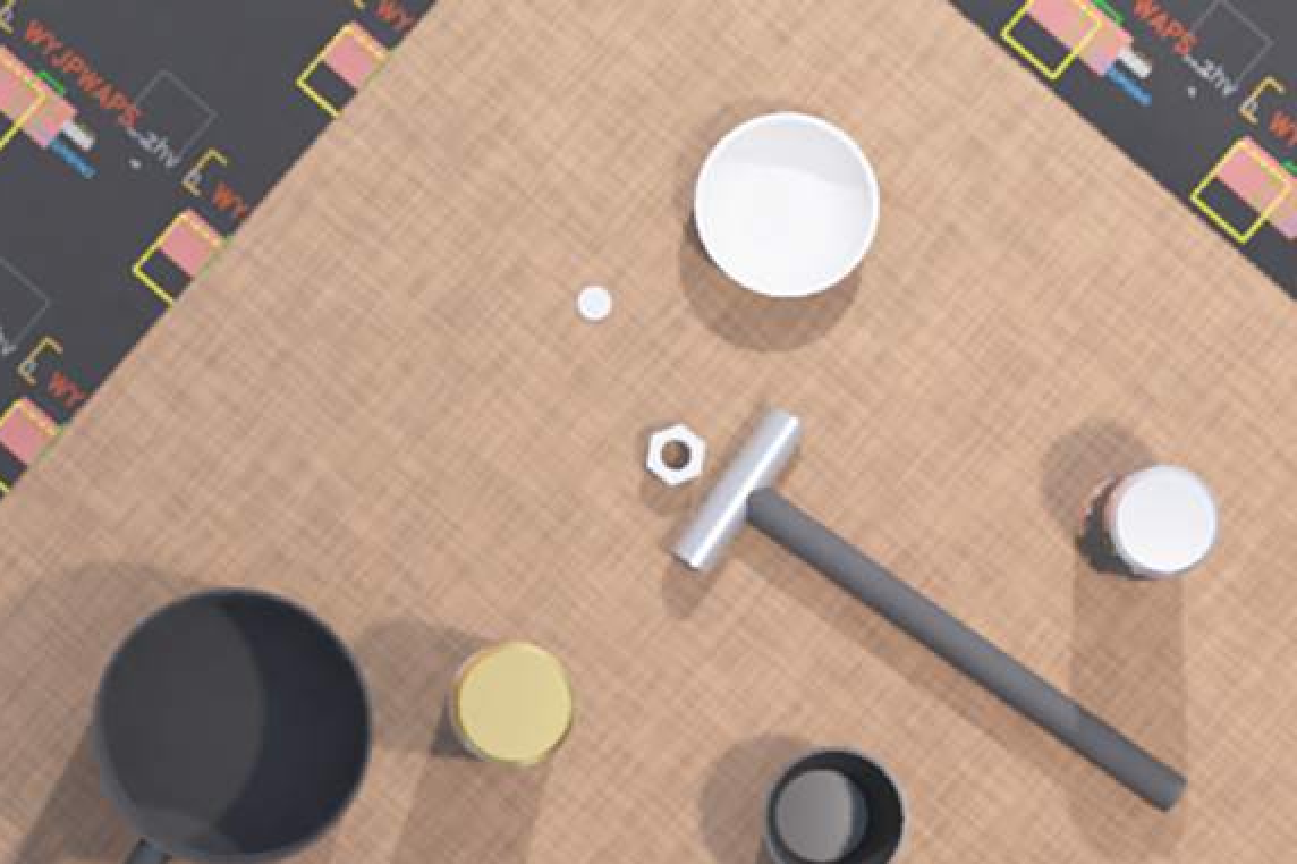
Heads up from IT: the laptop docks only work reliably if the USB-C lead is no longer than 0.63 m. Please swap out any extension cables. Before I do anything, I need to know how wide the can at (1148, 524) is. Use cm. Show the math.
Distance from the camera ~ 248.3 cm
Edges: (1137, 473), (1158, 577)
Size in the image = sqrt((1158 - 1137)**2 + (577 - 473)**2) = 106 px
Focal length ~ 4180 px
Physical size = distance from the camera * size in the image / focal length = 248.3 * 106 / 4180 = 6.3 cm
